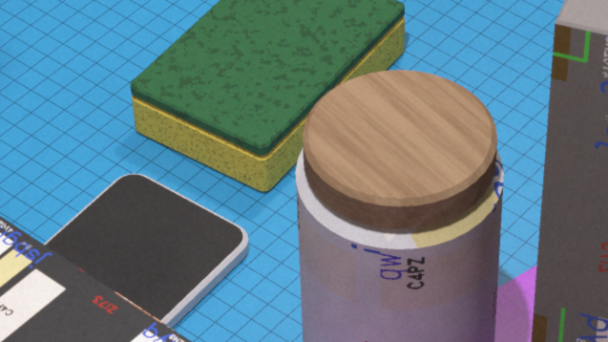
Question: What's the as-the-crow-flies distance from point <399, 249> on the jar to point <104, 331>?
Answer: Roughly 20.1 cm in a straight line.

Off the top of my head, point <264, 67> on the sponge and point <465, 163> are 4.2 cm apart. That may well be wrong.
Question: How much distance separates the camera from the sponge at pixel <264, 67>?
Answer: 93 cm.

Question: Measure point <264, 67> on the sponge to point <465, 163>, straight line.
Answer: About 20.4 cm.

